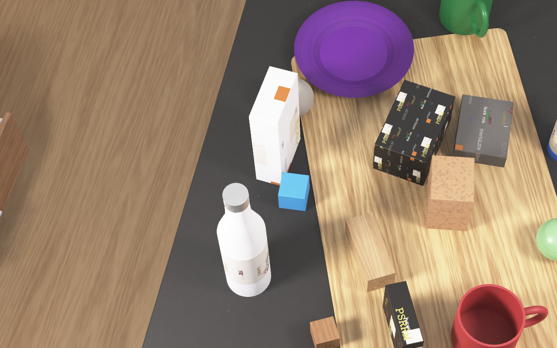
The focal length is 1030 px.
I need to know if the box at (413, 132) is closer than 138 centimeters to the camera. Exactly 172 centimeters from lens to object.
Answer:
No
